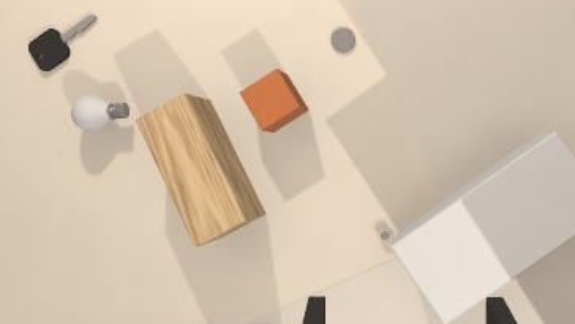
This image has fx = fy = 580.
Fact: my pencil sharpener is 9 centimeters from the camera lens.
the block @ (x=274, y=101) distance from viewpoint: 40.9 centimeters
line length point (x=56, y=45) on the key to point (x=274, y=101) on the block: 19.4 centimeters
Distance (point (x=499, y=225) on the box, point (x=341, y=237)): 13.2 centimeters
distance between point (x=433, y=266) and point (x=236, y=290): 16.9 centimeters
